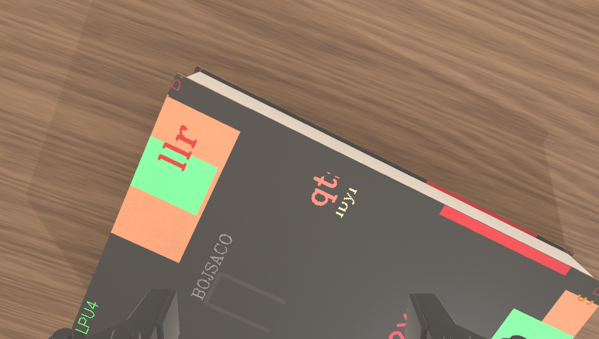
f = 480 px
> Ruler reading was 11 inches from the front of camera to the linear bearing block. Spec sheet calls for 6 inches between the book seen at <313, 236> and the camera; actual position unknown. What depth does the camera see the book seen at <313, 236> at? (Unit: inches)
7
